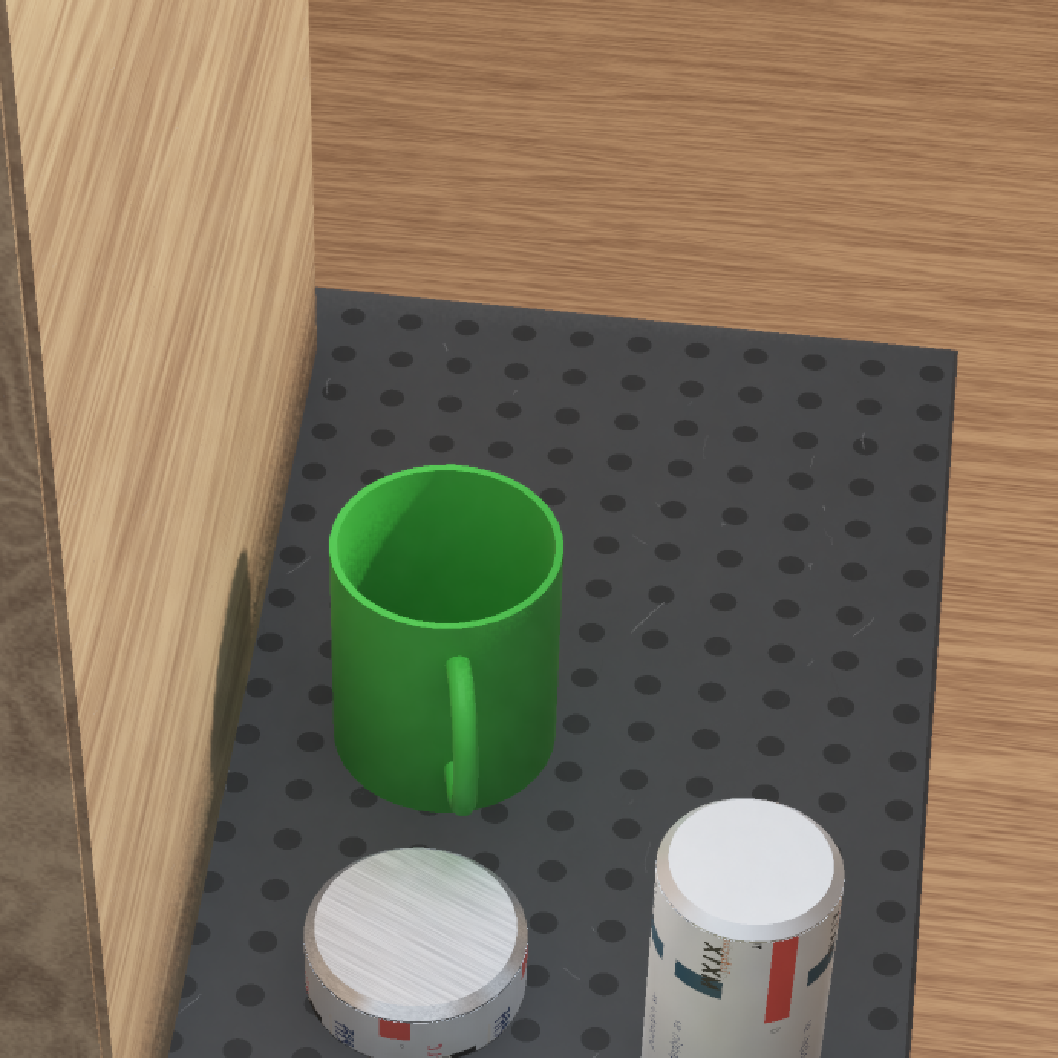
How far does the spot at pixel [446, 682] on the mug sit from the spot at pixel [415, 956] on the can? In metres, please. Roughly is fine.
~0.1 metres
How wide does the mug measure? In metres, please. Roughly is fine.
~0.1 metres
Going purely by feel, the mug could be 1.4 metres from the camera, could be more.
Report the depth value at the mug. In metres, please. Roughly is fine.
~1.3 metres
